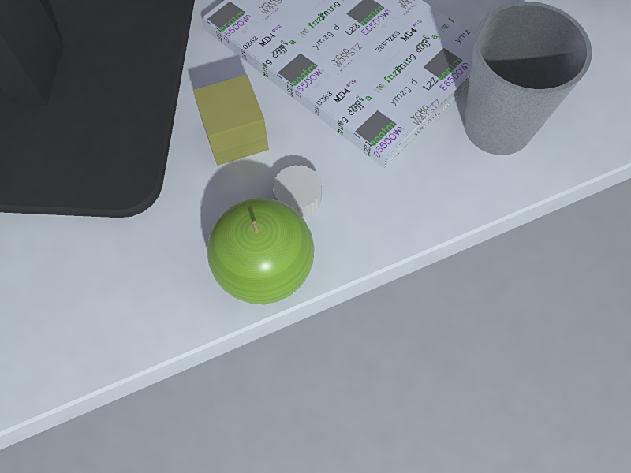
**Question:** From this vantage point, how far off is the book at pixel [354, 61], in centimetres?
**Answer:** 47.5 cm, roughly.

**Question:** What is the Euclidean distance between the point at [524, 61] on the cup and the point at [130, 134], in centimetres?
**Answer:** Roughly 27.6 cm in a straight line.

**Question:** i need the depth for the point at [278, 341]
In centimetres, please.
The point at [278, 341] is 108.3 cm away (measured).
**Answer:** Depth: 108.3 cm.

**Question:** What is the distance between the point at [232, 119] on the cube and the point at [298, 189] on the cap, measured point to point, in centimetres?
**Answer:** Straight line: 6.3 cm.

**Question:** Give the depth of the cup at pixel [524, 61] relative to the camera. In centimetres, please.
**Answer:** 43.8 cm.

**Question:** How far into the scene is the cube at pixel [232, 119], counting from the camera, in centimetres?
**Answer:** It's 42.6 cm away.

